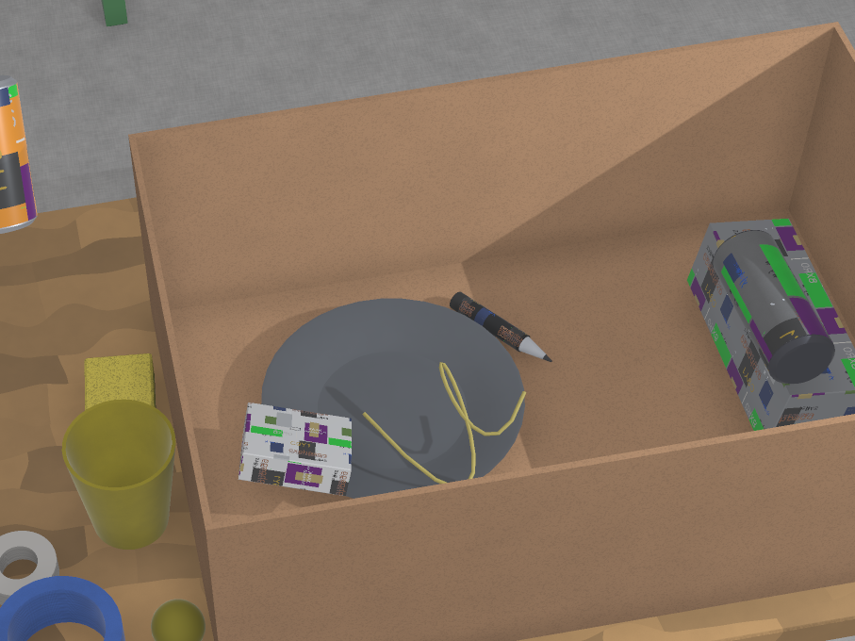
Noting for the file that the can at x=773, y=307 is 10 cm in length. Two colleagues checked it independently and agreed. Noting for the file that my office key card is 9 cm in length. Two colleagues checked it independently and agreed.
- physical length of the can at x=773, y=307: 10 cm
